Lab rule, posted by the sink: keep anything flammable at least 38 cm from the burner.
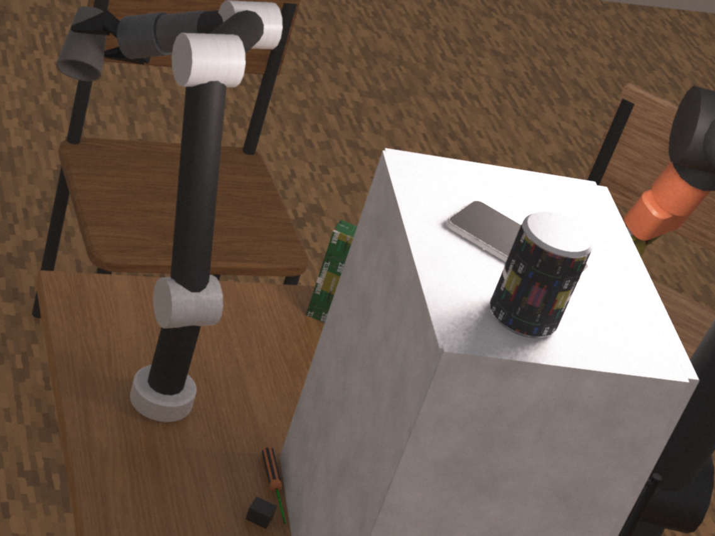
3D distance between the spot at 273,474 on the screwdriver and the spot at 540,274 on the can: 62 cm
